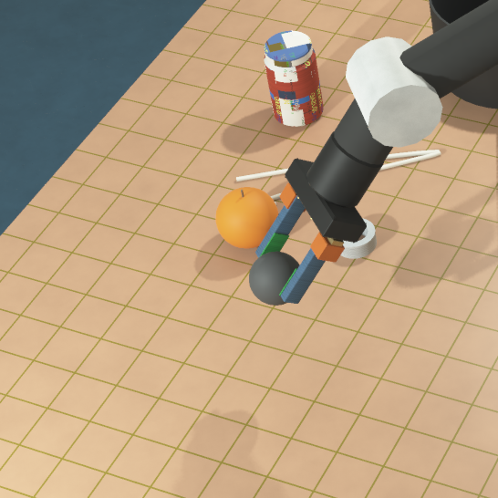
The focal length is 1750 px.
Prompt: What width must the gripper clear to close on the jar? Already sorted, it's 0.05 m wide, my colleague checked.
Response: 0.05 m wide.

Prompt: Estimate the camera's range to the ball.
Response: That's 1.47 m.

